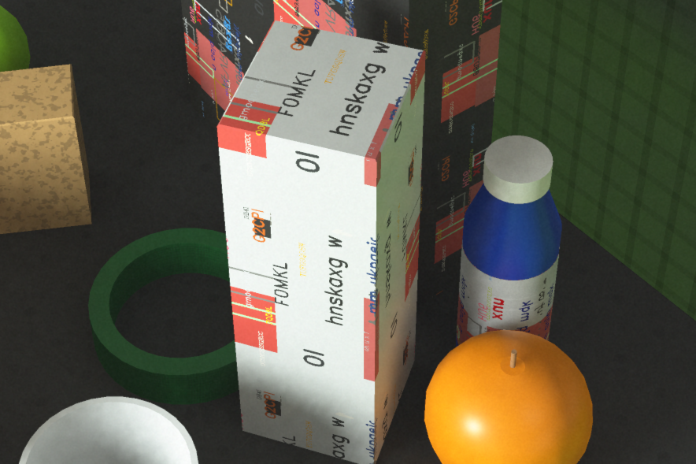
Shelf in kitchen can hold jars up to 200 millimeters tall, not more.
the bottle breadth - 44 millimeters
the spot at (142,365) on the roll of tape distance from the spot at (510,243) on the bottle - 192 millimeters
